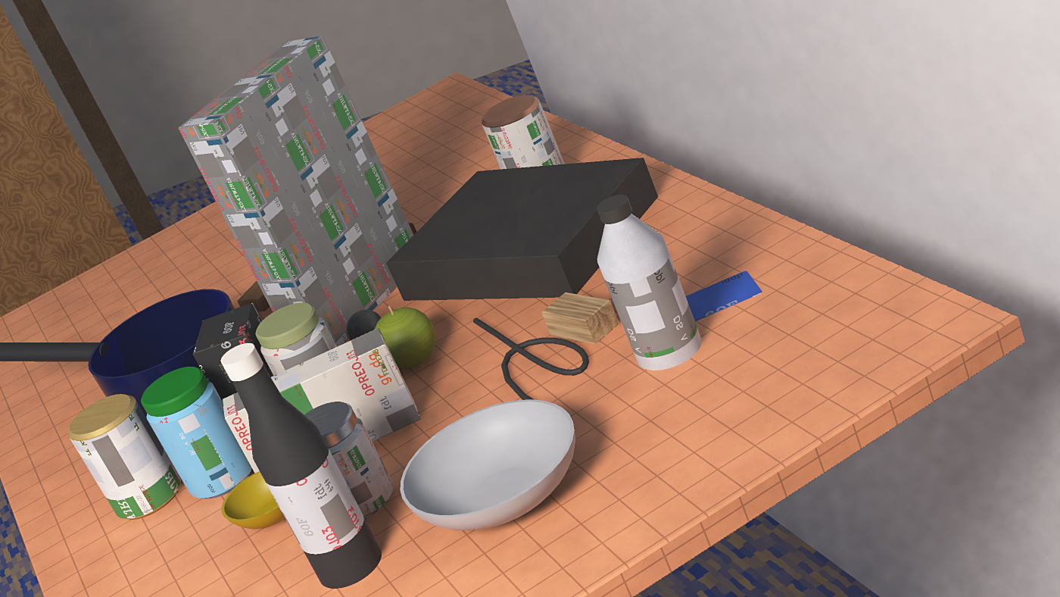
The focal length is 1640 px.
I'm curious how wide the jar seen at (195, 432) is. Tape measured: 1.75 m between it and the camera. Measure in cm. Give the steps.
Depth = 175.0 cm (from the question)
Endpoints: (166, 451), (224, 417)
Span in the image = √((224 - 166)² + (451 - 417)²) = 67 px
True span = depth · span in the image / focal length = 175.0 · 67 / 1640 = 7.1 cm
